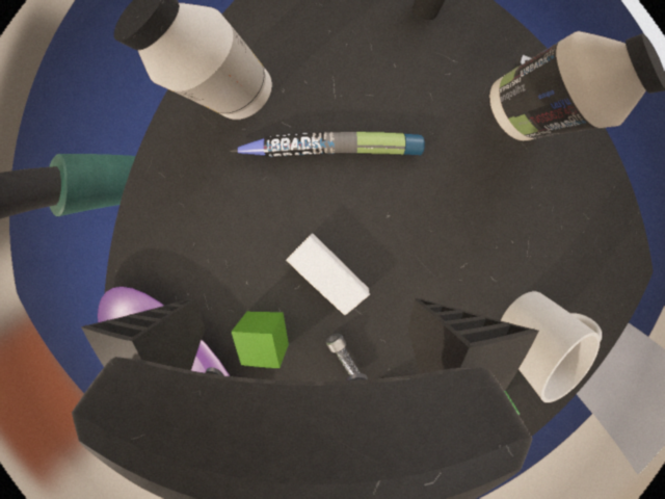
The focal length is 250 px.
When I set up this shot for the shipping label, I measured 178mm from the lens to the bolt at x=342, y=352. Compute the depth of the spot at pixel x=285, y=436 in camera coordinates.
28mm
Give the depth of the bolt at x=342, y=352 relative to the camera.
178mm
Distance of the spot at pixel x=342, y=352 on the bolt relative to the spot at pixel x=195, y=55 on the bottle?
205mm
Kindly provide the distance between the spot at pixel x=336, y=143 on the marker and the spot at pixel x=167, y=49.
107mm
